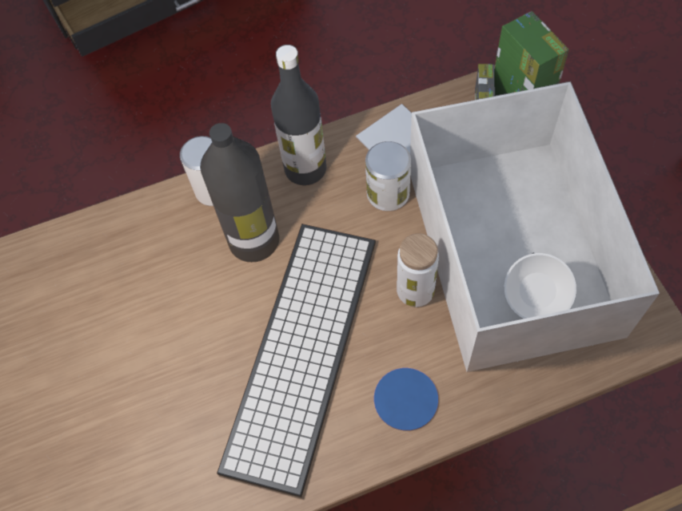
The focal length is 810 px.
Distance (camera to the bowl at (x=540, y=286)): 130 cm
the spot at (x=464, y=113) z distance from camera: 133.4 cm
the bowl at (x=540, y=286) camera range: 130 cm
